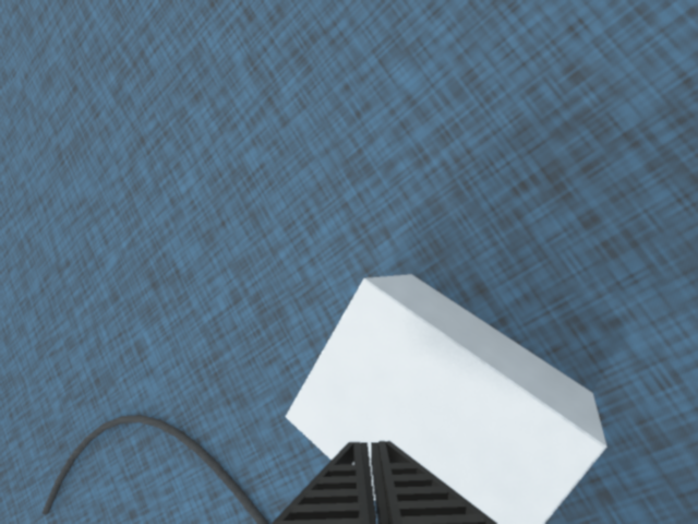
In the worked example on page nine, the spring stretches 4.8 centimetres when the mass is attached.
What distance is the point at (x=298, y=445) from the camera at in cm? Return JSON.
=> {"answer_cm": 29}
